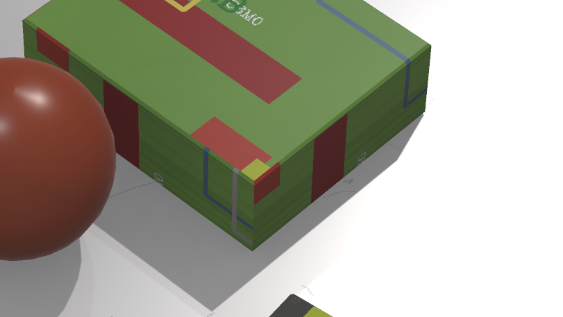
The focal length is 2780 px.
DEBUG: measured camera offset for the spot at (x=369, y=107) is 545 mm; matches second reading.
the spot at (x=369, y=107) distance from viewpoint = 545 mm
